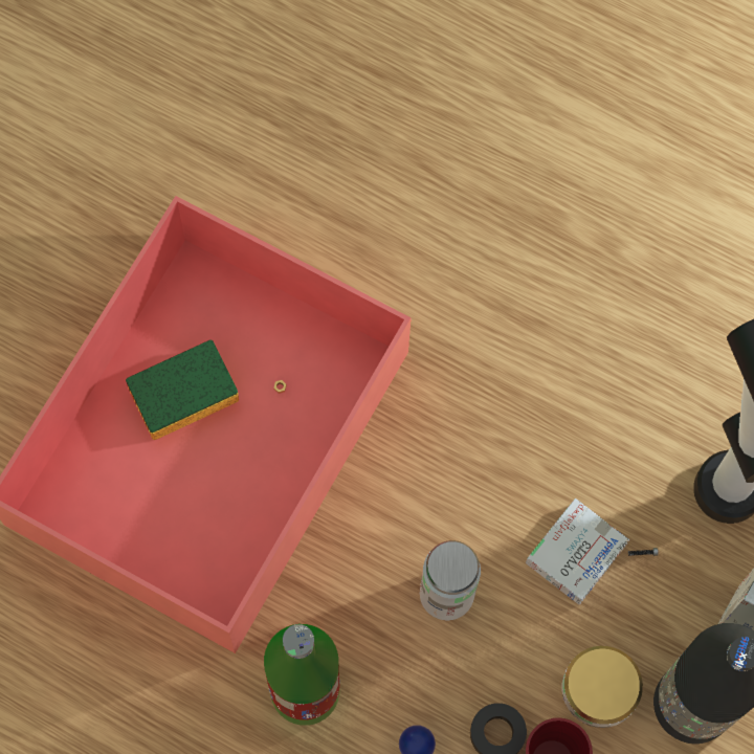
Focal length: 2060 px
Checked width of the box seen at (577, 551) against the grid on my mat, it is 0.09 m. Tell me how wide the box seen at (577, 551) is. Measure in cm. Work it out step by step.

Actual size = 9.0 cm, as given
Answer: 9.0 cm
